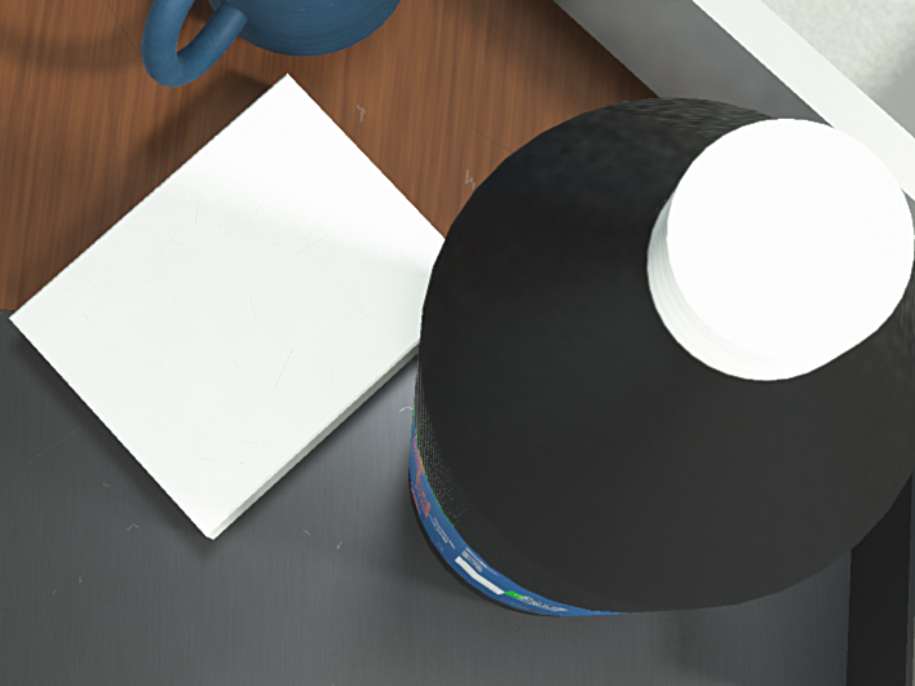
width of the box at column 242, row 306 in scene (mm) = 113
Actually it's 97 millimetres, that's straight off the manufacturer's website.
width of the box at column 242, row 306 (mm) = 97
